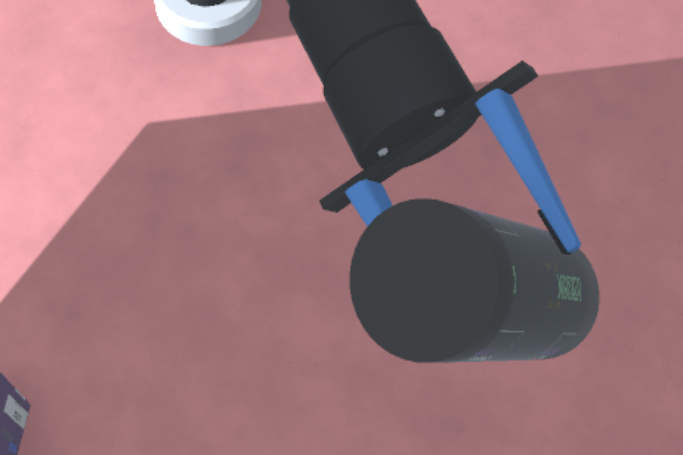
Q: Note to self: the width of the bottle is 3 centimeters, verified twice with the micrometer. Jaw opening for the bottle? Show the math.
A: True span ≈ 3.0 cm (your figure)
So the width is 3.0 cm.
